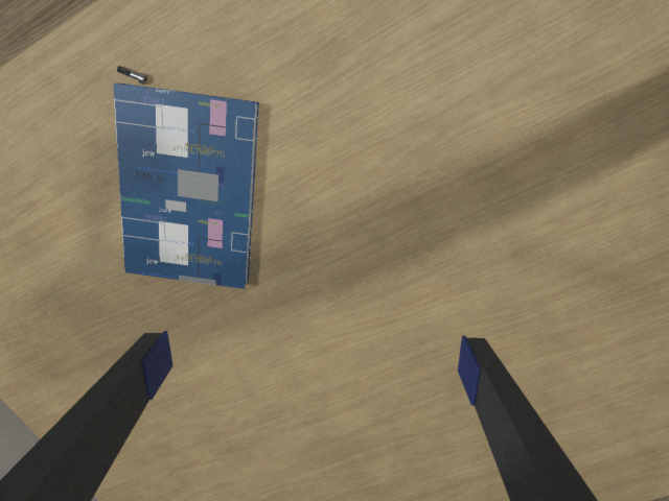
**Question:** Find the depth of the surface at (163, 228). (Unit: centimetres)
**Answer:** 41.7

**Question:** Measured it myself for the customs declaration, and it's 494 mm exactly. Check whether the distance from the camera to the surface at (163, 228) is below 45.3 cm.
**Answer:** No

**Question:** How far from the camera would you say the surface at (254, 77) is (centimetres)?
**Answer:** 44.7

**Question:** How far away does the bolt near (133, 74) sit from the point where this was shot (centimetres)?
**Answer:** 44.4

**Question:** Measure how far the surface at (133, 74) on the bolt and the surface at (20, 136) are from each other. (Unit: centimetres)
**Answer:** 16.3

